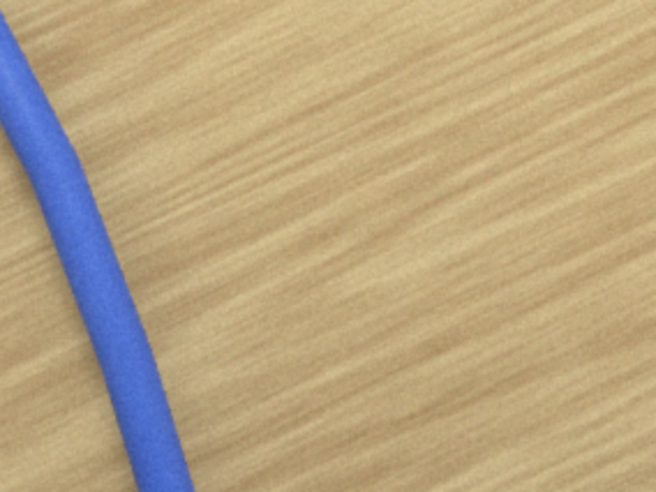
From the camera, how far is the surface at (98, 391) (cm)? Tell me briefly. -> Around 15.8 centimetres.
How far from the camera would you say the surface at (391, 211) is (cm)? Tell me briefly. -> It's about 15.8 centimetres away.
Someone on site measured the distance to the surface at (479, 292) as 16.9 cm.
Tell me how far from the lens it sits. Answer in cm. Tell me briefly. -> 16.9 centimetres.
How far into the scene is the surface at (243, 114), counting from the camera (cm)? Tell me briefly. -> The camera is 16.8 centimetres from the surface at (243, 114).
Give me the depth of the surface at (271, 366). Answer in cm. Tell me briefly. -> That's 16.9 centimetres.
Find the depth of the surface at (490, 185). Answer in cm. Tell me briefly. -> That's 16.9 centimetres.
